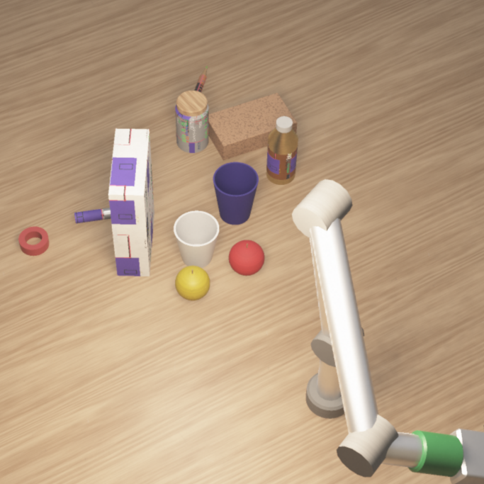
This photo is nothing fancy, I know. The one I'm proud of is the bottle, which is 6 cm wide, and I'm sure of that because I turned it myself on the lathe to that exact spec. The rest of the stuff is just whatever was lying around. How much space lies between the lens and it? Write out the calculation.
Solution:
Actual span = 6.0 cm (as stated)
Opposite edges: (267, 149), (297, 151)
Apparent span = √((297 - 267)² + (151 - 149)²) = 30 px
Focal length ≈ 1170 px
Distance = focal length × actual span / apparent span = 1170 × 6.0 / 30 = 234.0 cm
